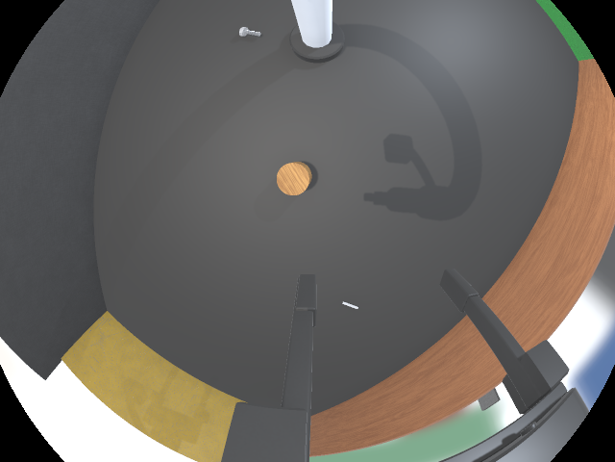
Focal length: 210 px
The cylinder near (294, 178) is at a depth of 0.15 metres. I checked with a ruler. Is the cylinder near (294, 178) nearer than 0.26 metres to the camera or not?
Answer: Yes.
